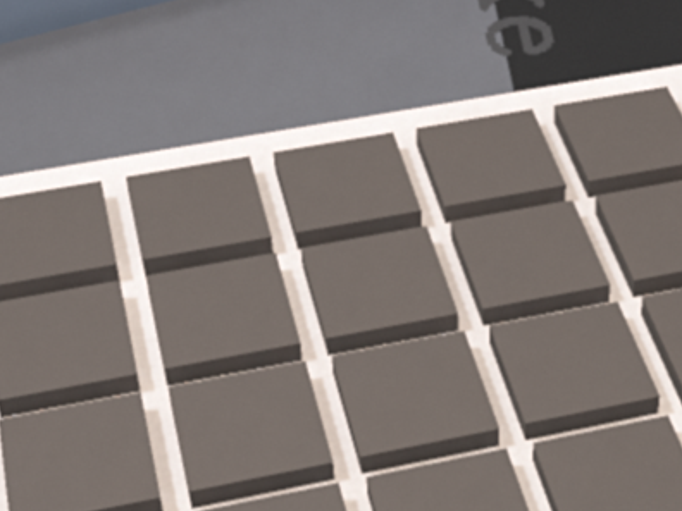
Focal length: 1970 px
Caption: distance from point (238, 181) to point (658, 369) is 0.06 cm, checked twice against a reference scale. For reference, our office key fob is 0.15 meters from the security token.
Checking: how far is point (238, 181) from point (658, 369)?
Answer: 0.06 cm can't be right. It looks like about 0.06 meters.
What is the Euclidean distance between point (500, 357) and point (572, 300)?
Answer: 0.014 meters
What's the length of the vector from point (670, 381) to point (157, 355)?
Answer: 0.061 meters
